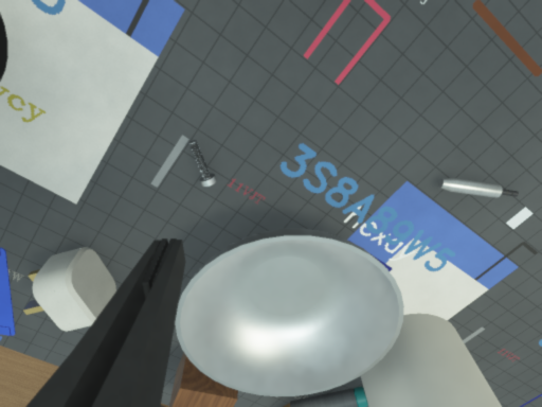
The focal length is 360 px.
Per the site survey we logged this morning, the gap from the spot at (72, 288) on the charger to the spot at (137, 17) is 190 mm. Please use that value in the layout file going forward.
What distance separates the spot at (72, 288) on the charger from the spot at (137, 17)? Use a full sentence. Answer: Between the spot at (72, 288) on the charger and the spot at (137, 17), the distance is 190 mm.
